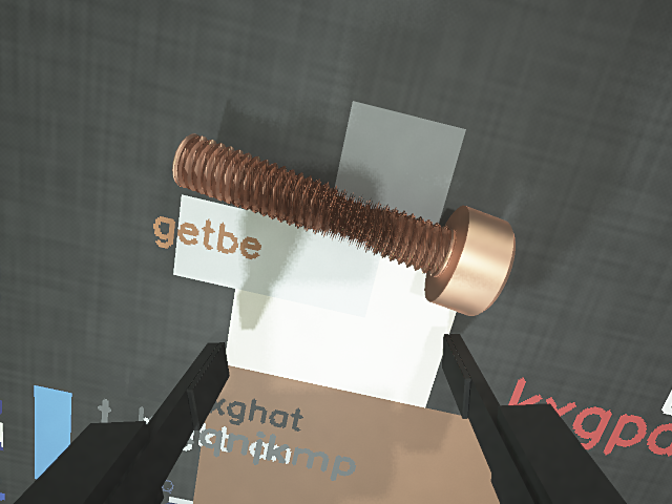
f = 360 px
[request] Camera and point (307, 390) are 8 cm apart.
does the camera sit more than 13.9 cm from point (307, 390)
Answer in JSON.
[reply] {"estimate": false}
